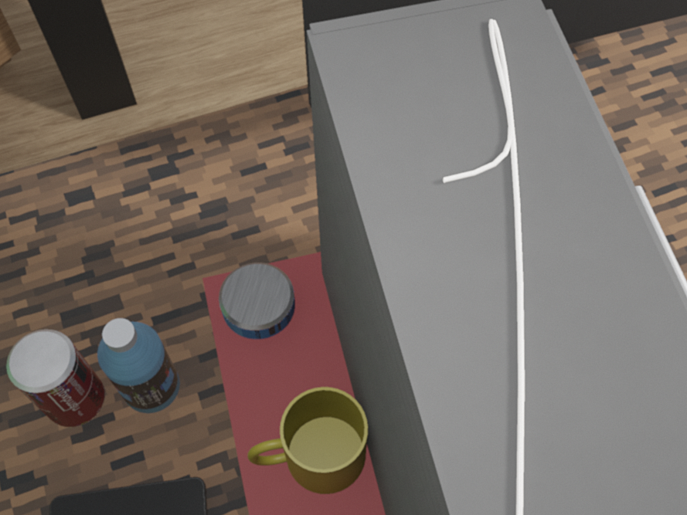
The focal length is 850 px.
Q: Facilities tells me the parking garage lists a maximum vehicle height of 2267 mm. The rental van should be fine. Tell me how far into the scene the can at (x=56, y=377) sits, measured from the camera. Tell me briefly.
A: The can at (x=56, y=377) sits about 826 mm away.
